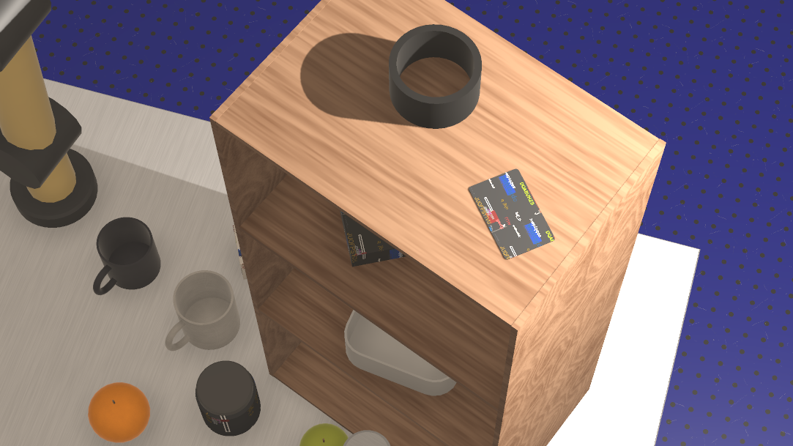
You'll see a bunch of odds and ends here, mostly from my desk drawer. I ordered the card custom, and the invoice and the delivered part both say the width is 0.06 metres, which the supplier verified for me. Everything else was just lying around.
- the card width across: 0.06 metres
